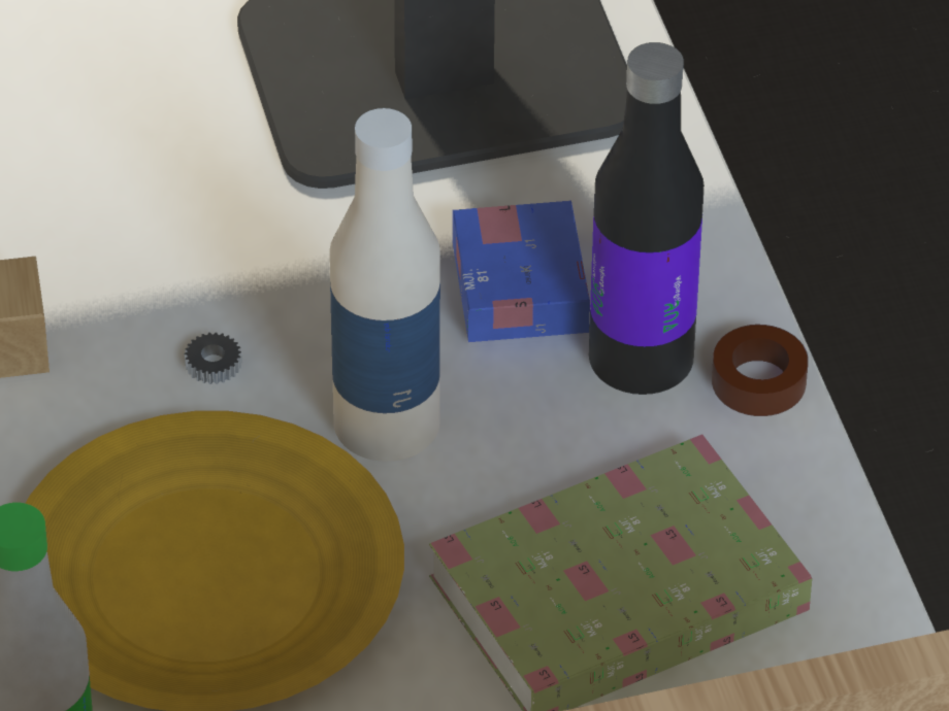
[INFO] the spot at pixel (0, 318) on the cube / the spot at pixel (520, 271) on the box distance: 0.3 metres
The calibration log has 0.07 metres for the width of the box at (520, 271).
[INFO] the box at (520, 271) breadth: 0.07 metres
